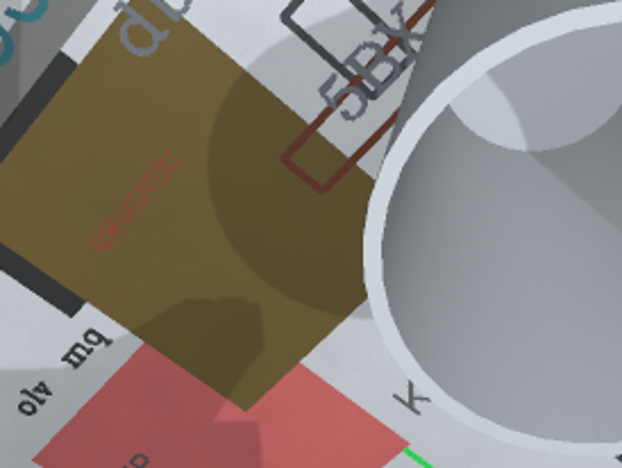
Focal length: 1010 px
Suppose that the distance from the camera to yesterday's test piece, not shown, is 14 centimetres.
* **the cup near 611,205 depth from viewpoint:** 23.6 centimetres
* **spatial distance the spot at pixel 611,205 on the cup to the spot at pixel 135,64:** 12.7 centimetres
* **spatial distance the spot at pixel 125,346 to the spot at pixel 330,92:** 10.3 centimetres
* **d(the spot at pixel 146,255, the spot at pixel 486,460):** 12.6 centimetres
